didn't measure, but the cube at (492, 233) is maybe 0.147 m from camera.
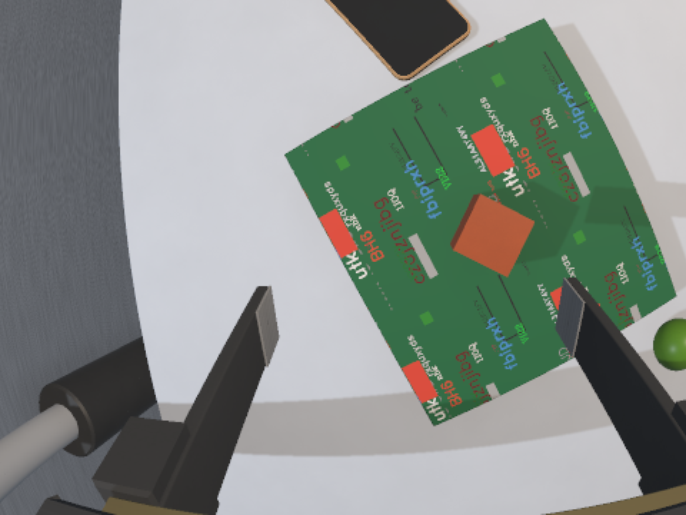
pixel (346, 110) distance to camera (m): 0.326
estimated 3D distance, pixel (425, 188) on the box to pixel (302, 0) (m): 0.188
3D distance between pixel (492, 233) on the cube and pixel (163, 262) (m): 0.275
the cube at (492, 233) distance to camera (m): 0.253
